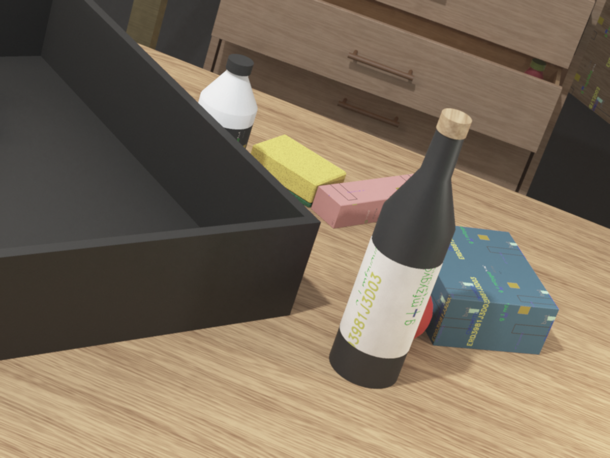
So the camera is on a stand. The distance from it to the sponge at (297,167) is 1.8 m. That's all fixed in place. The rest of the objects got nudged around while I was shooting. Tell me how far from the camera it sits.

1.8 m

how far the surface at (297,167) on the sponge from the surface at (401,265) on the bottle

0.4 m

